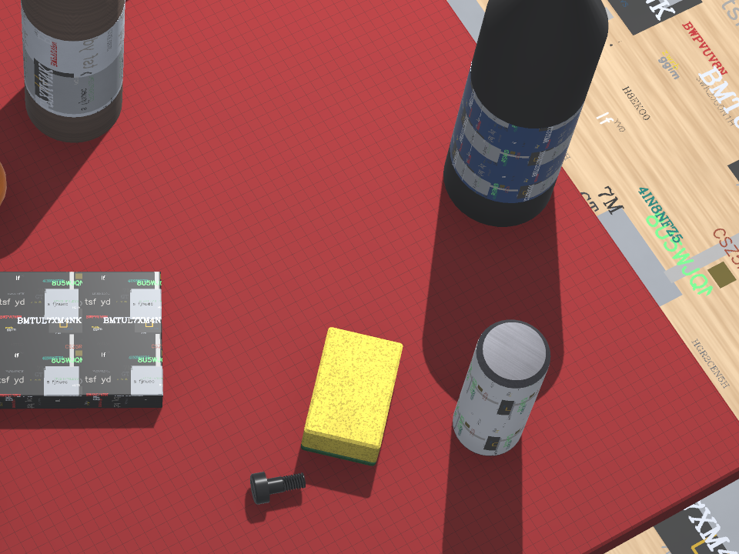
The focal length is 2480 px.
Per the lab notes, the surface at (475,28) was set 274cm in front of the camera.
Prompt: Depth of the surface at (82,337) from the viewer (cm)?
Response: Depth: 183cm.

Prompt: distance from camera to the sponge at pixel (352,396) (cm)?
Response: That's 182cm.

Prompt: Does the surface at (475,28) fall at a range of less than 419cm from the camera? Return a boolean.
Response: True

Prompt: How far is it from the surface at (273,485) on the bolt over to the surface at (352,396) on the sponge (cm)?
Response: Straight line: 9cm.

